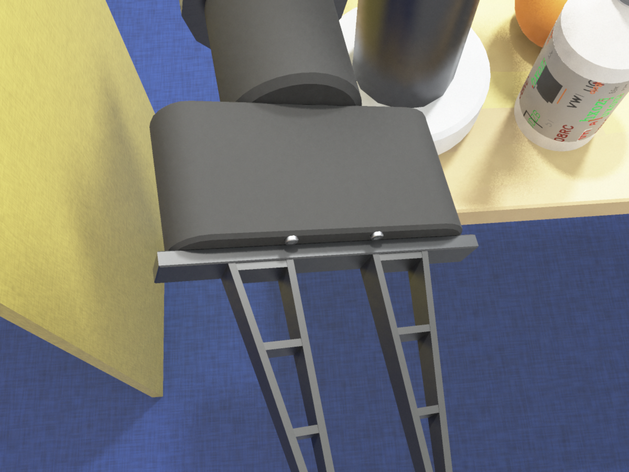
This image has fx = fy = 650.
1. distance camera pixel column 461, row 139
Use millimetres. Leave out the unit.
507
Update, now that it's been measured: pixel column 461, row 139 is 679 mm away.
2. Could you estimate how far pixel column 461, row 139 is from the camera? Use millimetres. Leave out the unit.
679
